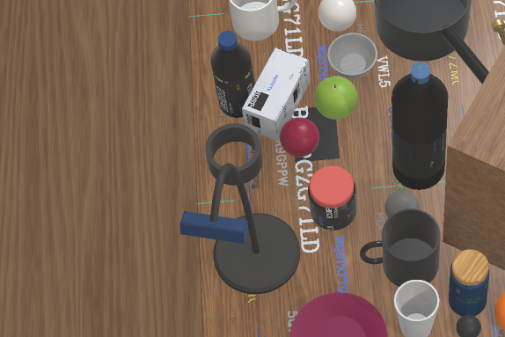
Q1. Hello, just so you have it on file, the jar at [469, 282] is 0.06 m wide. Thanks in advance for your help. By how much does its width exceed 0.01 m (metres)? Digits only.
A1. 0.05

